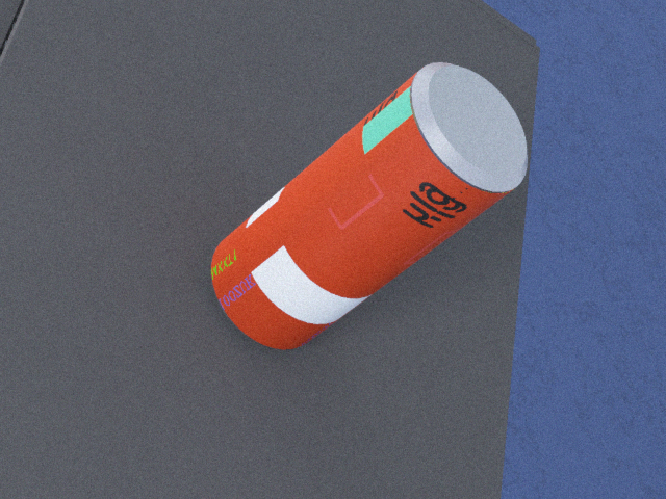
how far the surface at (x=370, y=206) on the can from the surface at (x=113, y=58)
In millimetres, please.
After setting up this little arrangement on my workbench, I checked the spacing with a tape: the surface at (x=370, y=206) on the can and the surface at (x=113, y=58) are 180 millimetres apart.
180 millimetres
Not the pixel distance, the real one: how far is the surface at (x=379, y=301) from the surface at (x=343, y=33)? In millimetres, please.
173 millimetres
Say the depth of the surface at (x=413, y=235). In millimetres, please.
647 millimetres
